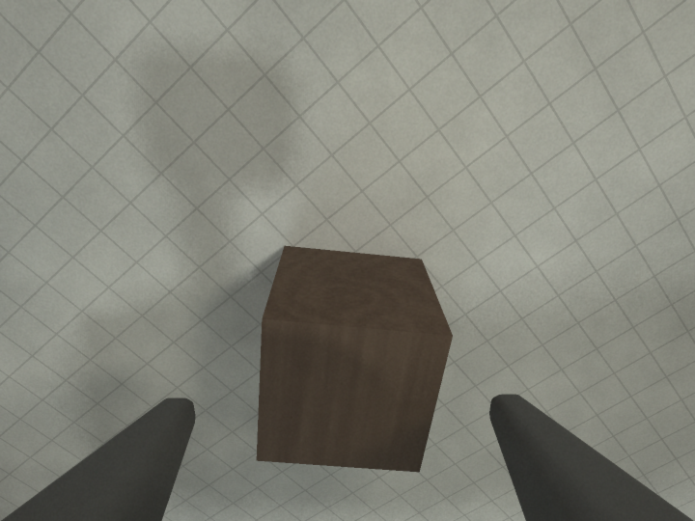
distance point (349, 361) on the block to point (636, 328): 4.3 inches
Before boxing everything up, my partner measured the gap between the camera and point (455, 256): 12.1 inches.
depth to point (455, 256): 12.1 inches
